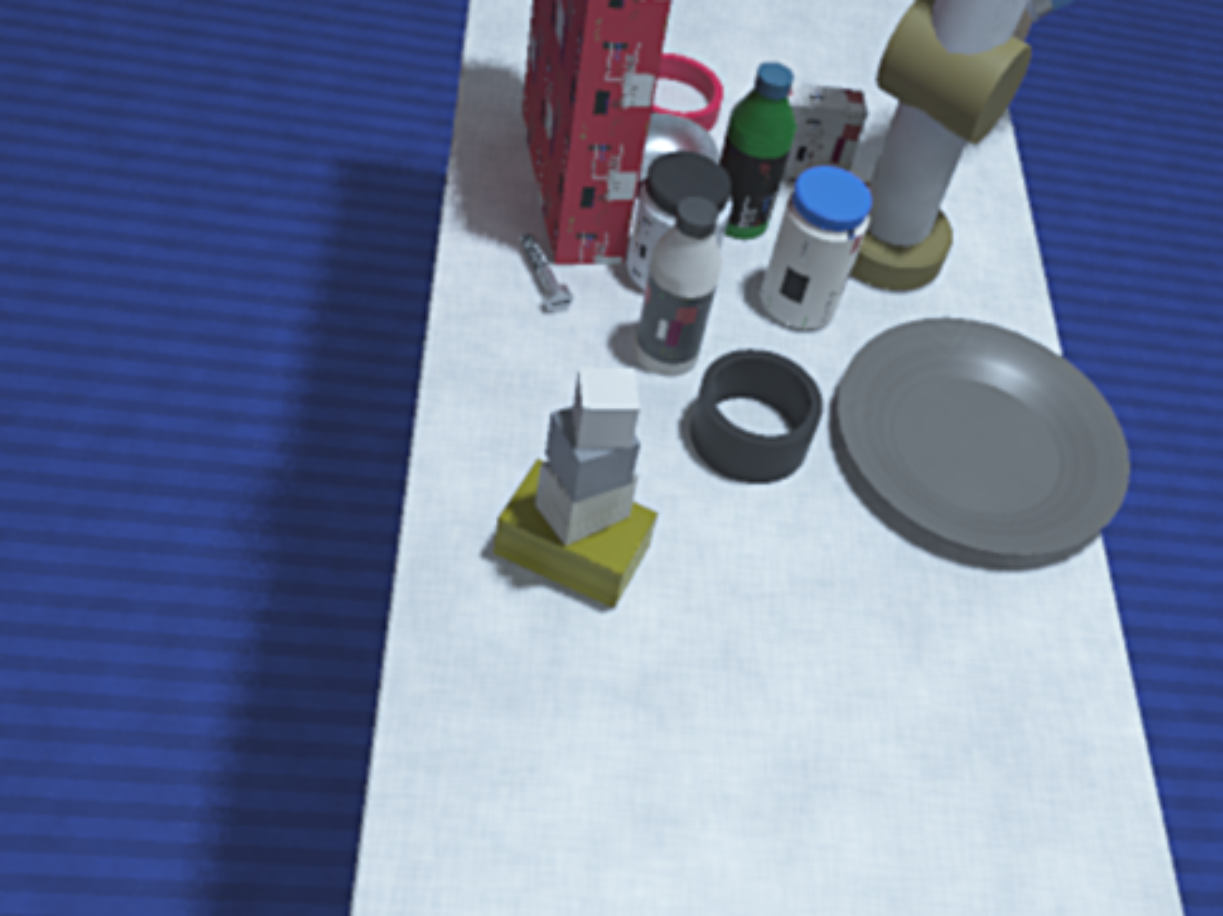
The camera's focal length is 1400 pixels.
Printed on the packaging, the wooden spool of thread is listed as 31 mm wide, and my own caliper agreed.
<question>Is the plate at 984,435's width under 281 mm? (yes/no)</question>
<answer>yes</answer>
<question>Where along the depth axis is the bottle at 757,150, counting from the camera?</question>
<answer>1136 mm</answer>
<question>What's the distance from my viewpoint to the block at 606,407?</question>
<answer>848 mm</answer>
